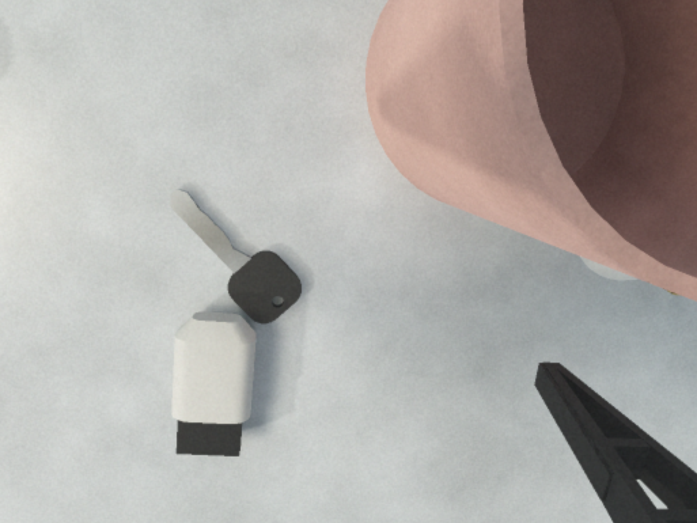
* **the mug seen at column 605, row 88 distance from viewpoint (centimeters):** 18.2
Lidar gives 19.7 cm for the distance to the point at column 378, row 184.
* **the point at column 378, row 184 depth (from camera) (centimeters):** 19.7
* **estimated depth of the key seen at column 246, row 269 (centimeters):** 19.4
